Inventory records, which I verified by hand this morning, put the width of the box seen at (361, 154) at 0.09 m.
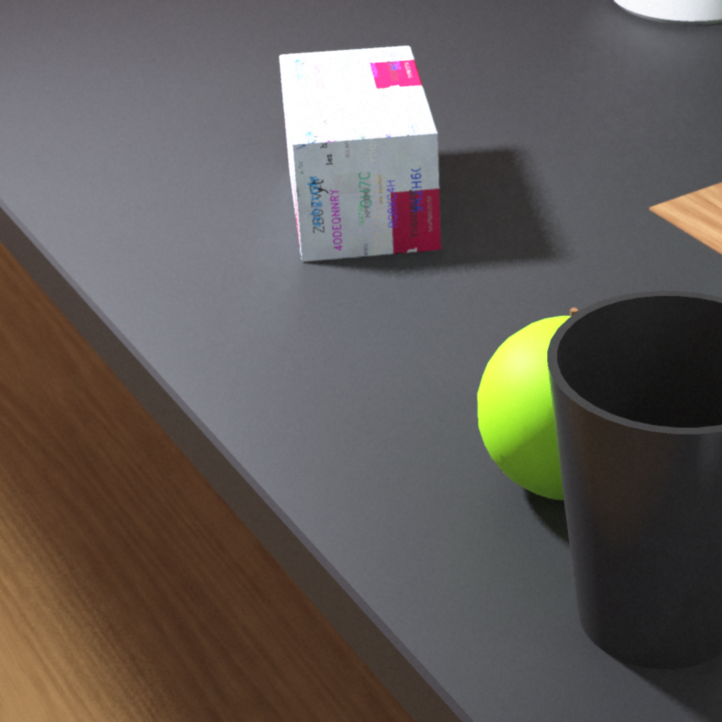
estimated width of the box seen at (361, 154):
0.09 m
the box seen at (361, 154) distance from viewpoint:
0.97 m
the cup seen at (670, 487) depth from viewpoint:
0.64 m
